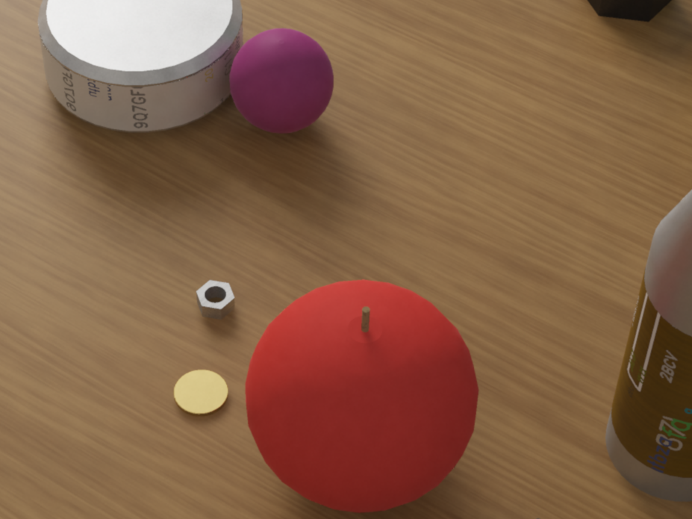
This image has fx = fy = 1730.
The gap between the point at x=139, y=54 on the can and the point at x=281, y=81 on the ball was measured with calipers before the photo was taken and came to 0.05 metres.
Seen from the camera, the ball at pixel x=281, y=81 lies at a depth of 0.575 metres.
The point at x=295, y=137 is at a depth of 0.6 metres.
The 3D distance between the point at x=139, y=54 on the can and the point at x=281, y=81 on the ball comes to 0.05 metres.
